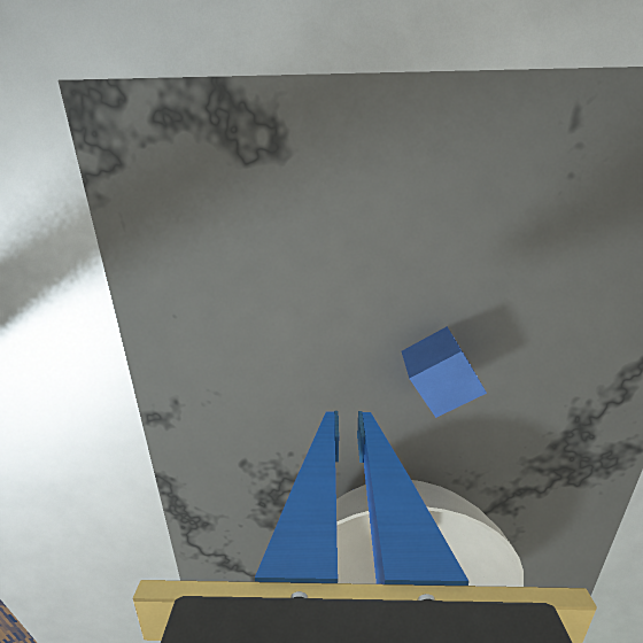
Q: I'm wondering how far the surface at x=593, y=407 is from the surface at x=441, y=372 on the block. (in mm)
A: 145 mm
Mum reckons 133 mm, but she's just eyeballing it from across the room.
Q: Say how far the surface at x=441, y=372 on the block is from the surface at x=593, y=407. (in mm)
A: 145 mm
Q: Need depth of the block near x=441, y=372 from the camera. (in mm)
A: 263 mm
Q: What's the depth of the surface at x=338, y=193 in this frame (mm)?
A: 256 mm
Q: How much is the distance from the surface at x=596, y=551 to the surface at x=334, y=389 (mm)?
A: 302 mm
